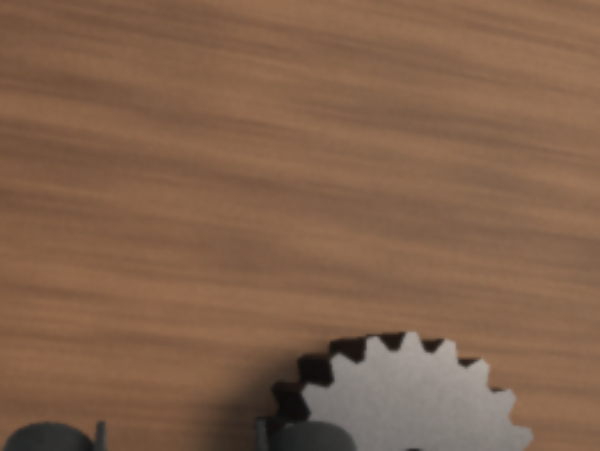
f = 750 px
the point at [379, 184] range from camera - 12.3cm
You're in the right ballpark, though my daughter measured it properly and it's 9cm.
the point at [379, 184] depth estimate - 9cm
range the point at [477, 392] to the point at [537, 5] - 5.3cm
